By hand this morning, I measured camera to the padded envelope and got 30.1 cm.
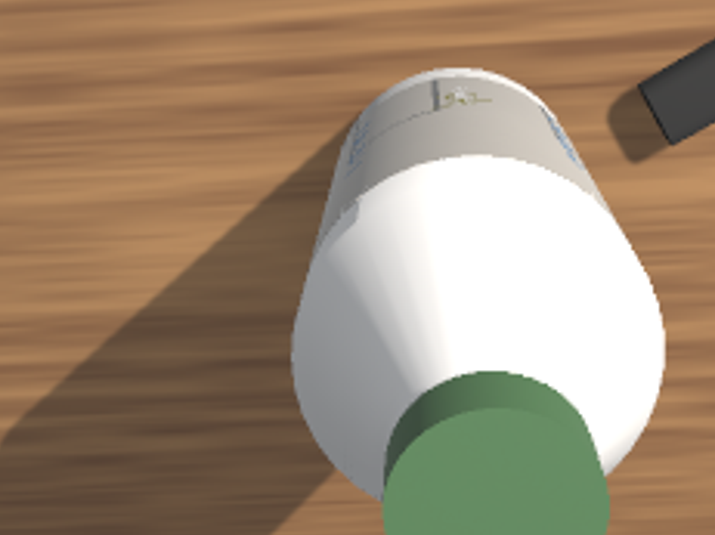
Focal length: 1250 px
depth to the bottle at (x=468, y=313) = 18.5 cm
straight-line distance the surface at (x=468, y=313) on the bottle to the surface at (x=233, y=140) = 16.2 cm
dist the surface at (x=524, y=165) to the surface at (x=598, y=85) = 11.4 cm
